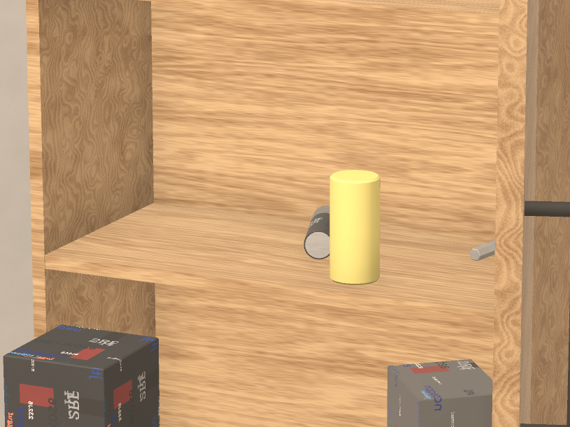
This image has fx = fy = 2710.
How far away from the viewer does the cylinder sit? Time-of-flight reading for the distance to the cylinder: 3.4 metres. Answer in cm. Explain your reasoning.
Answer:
Distance from the camera ~ 340.0 cm (given)
No estimate is needed, so the answer is 340.0 cm.
